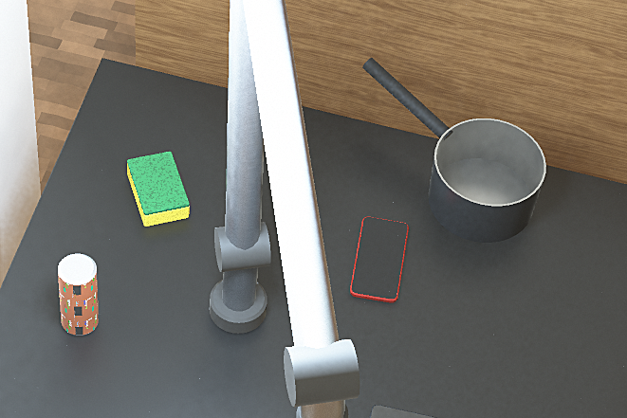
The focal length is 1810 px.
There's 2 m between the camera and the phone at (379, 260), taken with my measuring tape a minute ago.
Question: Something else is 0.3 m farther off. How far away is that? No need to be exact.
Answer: 2.3 m

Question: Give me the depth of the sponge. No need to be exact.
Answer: Around 2 m

